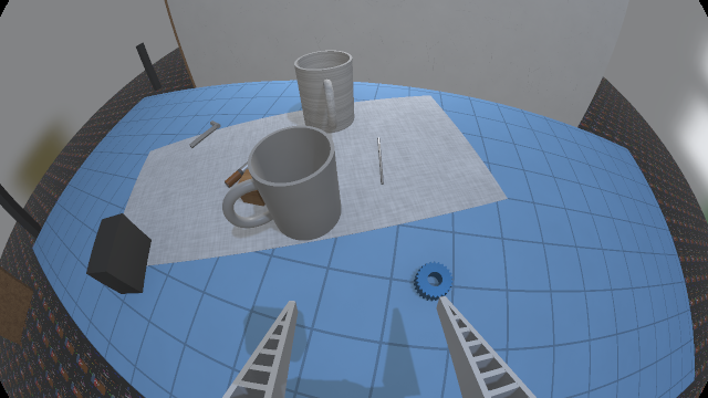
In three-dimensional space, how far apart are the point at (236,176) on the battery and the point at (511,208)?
32.1 centimeters
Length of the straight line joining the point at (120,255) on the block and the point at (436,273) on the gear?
30.6 centimeters
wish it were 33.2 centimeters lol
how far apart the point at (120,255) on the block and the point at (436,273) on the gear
30.6 centimeters
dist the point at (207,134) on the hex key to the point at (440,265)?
37.2 centimeters
